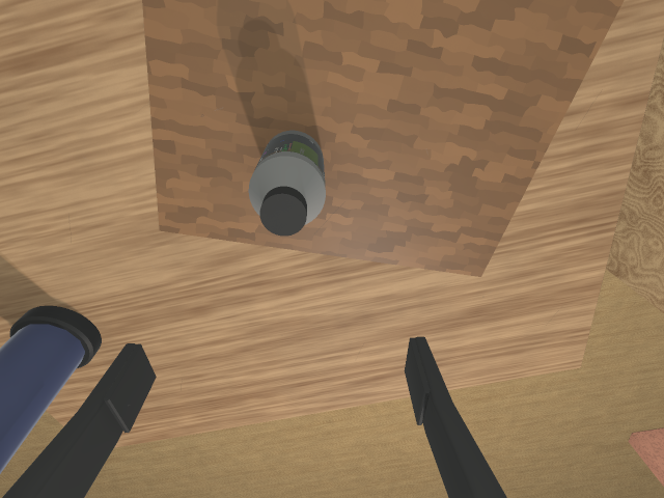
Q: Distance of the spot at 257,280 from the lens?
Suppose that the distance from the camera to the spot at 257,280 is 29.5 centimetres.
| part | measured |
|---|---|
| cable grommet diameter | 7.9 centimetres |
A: 29.5 centimetres
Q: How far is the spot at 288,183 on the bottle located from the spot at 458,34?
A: 14.3 centimetres
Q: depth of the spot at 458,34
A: 20.5 centimetres
